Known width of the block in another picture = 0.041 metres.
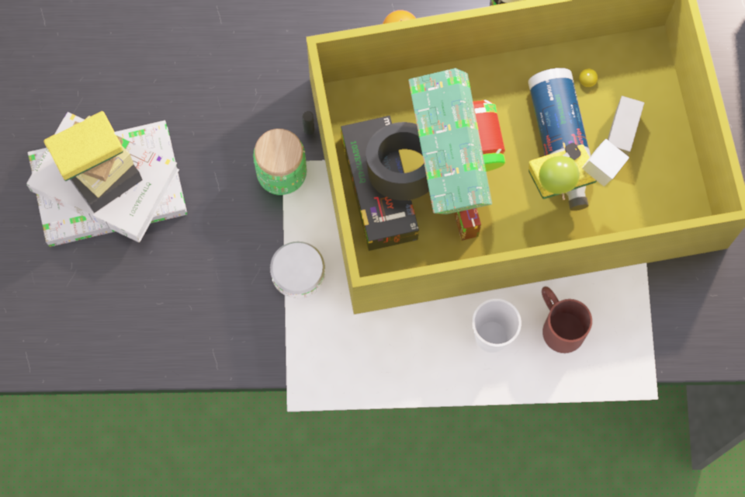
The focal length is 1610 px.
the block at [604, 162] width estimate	0.04 metres
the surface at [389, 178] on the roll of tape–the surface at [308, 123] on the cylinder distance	0.19 metres
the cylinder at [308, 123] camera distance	2.54 metres
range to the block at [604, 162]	2.42 metres
